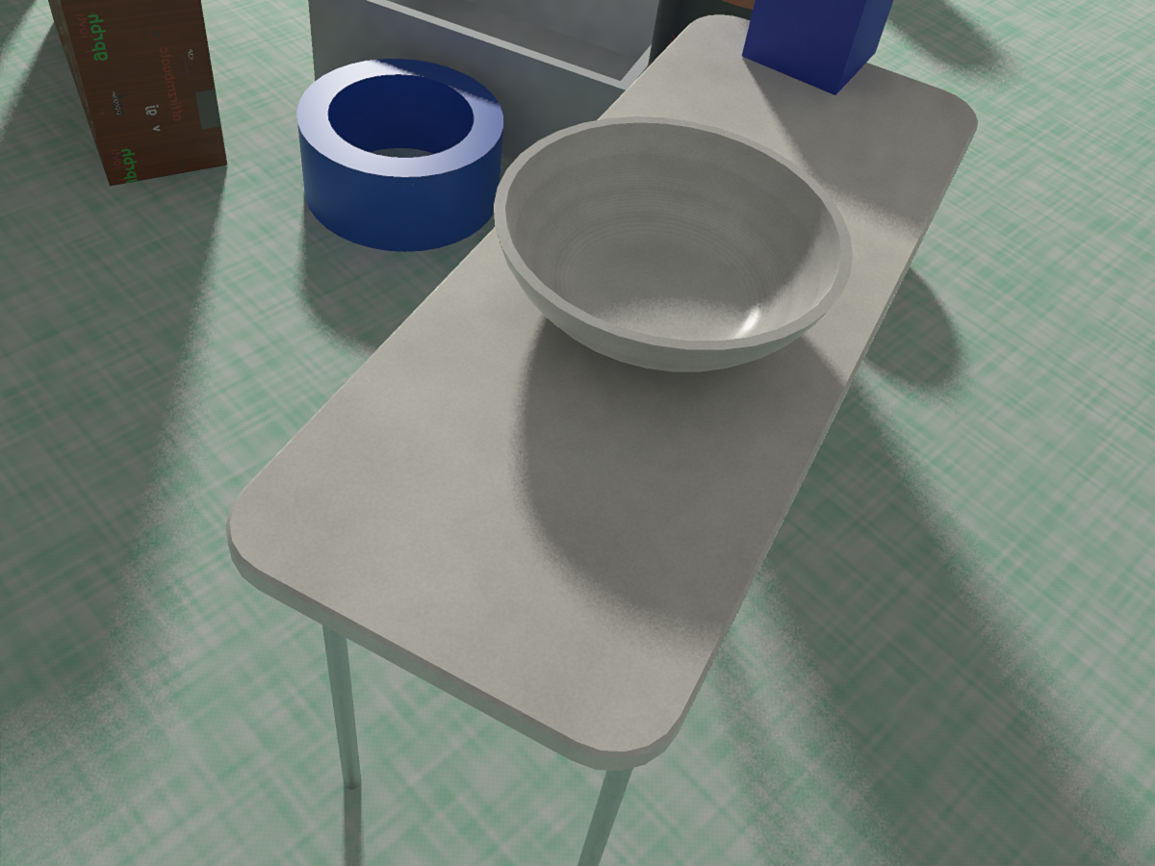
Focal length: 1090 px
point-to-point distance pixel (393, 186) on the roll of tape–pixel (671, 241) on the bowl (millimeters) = 265
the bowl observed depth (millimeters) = 316
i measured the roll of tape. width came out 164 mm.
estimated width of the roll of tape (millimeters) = 164
